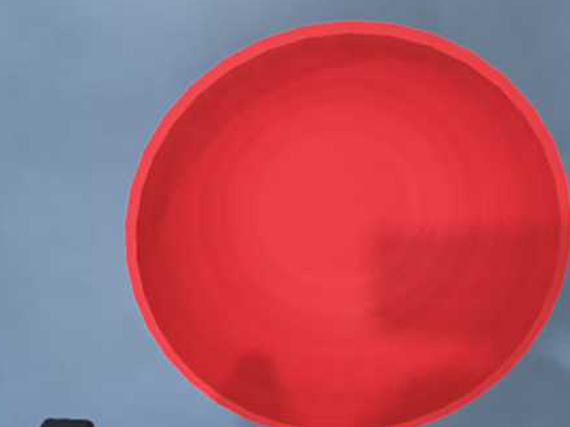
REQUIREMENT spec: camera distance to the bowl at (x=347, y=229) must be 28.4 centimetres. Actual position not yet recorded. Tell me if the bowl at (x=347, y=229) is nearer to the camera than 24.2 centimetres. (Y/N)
Y
